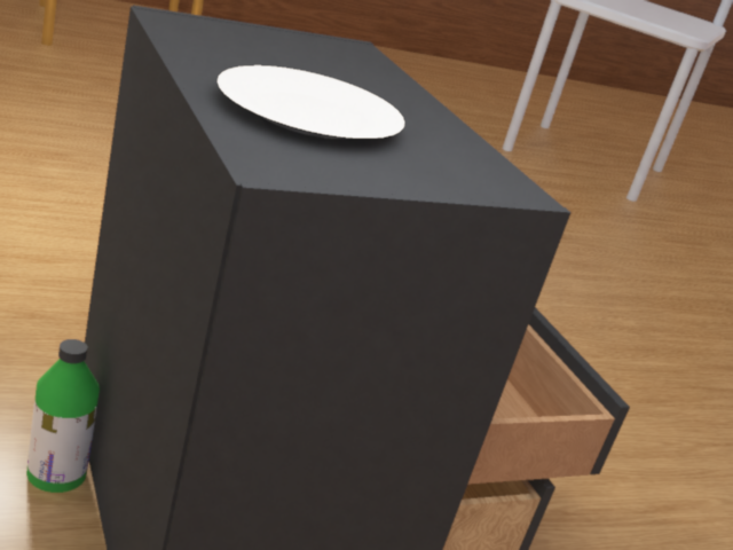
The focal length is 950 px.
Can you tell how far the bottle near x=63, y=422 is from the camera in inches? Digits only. 41.9
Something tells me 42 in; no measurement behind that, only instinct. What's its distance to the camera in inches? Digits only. 41.9
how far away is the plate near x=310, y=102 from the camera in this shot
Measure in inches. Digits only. 34.6
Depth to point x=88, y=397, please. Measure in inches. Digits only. 42.1
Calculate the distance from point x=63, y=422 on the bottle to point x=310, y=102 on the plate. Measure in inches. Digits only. 18.6
